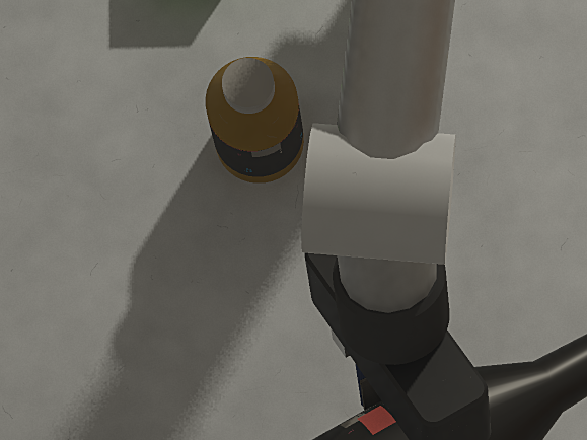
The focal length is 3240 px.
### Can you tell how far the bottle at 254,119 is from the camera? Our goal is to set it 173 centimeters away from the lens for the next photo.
188 centimeters

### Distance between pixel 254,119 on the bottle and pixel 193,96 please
12 centimeters

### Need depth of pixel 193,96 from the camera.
200 centimeters

